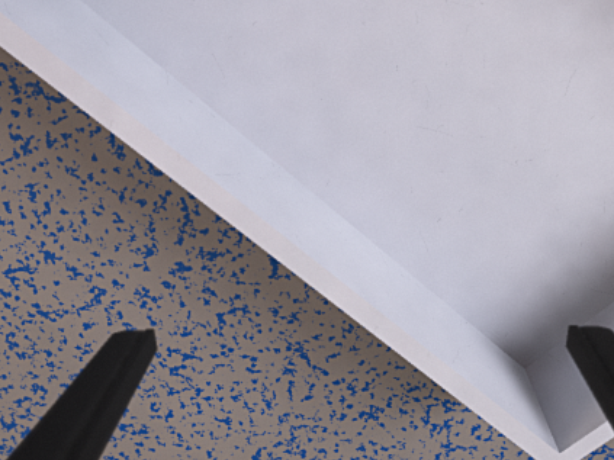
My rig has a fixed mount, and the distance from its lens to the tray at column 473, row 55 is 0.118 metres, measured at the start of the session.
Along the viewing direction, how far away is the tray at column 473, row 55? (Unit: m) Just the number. 0.118
